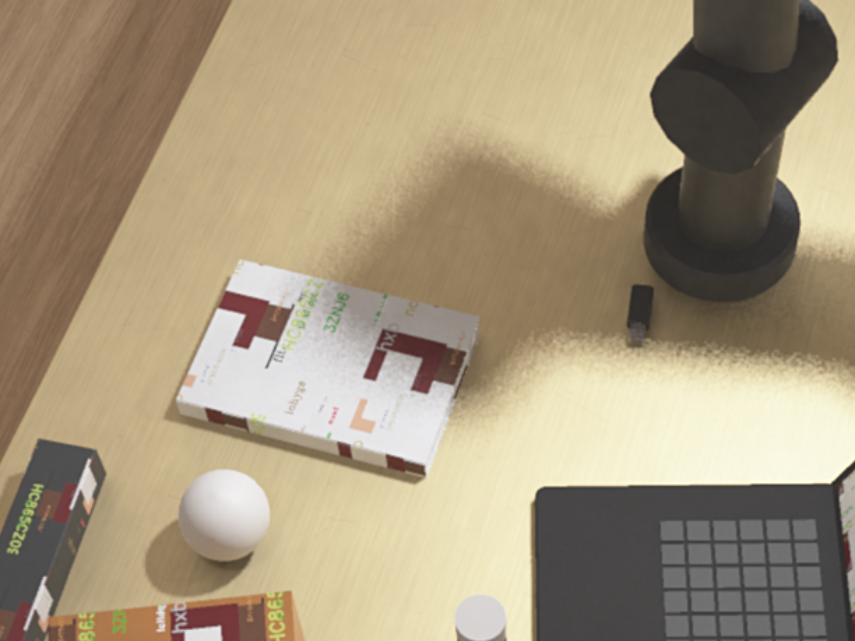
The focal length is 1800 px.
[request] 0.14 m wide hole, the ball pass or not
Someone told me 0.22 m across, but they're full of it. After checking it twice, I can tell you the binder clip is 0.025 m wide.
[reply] Yes.
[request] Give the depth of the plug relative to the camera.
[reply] I'd estimate 1.4 m.
